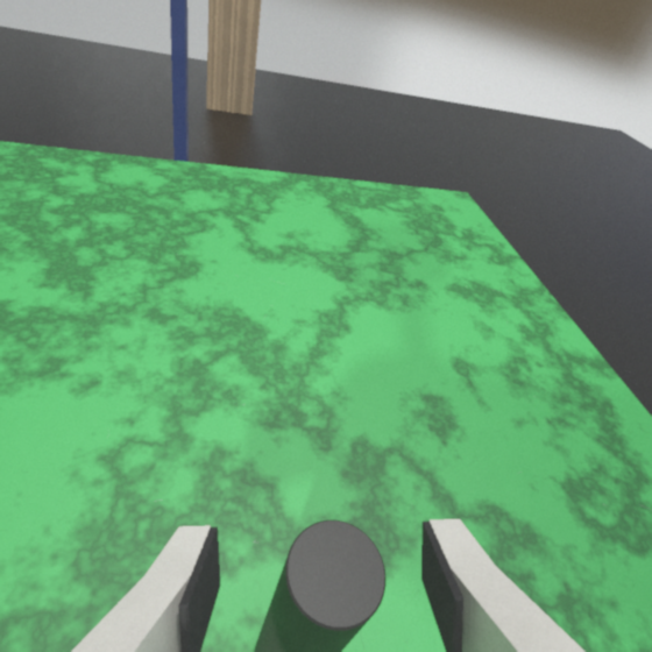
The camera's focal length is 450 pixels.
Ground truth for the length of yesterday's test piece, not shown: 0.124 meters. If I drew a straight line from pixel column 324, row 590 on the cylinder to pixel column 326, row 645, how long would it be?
approx. 0.015 meters
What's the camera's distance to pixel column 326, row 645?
approx. 0.102 meters
